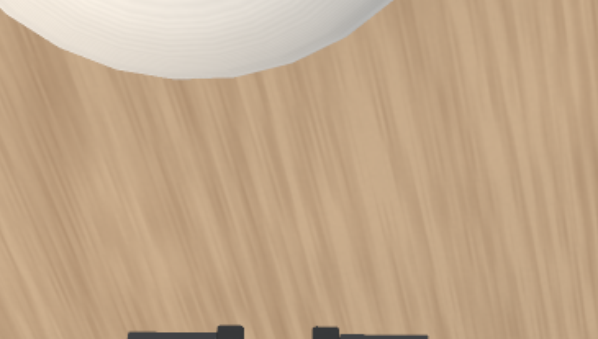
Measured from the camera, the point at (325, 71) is 13.8cm away.
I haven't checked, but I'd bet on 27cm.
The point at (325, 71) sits 13.8cm from the camera.
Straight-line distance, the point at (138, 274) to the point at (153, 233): 0.7cm.
